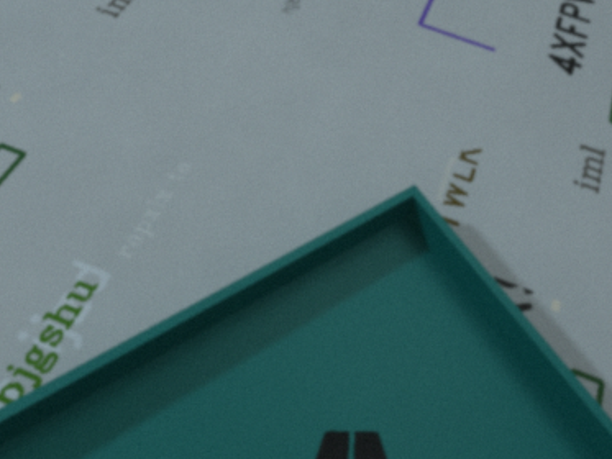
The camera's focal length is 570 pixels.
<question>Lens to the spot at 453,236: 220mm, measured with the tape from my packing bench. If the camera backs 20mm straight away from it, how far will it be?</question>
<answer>240mm</answer>
